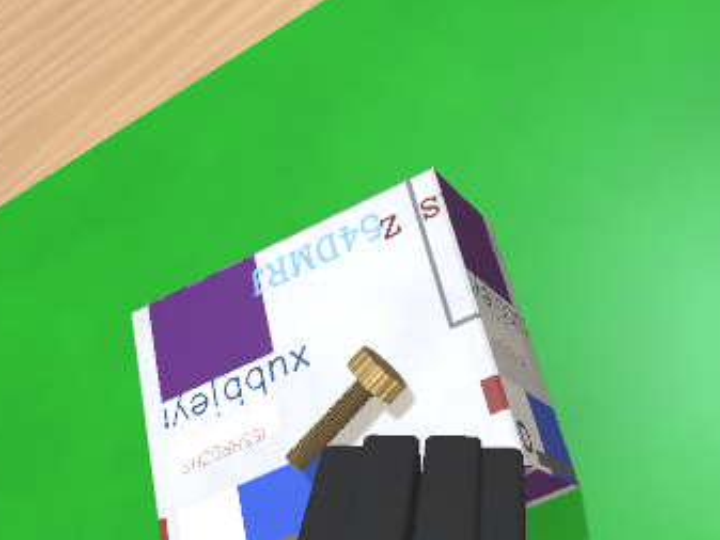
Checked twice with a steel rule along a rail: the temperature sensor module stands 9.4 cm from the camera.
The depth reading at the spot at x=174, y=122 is 31.6 cm.
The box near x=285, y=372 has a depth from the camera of 22.3 cm.
